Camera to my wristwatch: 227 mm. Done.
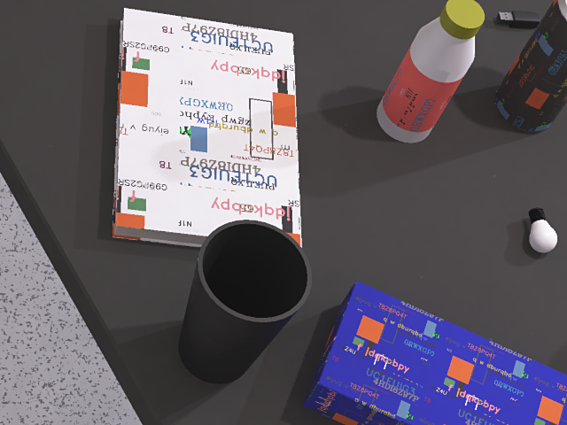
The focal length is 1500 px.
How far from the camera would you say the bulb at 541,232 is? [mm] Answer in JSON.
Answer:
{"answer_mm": 1149}
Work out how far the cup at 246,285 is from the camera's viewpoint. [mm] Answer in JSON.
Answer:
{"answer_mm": 1019}
